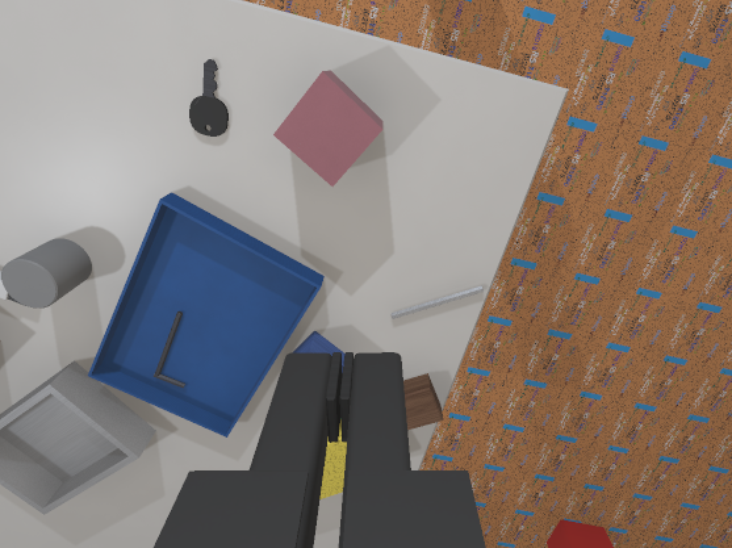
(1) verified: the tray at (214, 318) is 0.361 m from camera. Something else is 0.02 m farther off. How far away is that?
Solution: 0.381 m
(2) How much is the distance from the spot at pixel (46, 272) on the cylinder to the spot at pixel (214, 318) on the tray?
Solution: about 0.113 m
